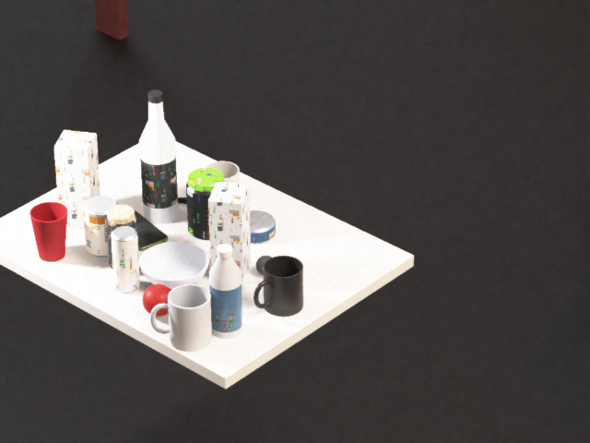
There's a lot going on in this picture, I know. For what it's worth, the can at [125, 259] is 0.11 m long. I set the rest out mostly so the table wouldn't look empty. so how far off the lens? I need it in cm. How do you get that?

Real span = 11.0 cm, as given
Endpoints: (124, 226), (127, 291)
Span in the image = sqrt((127 - 124)^2 + (291 - 226)^2) = 65 px
Focal length ≈ 2300 px
Distance from the camera = focal length * real span / span in the image = 2300 * 11.0 / 65 = 389.2 cm
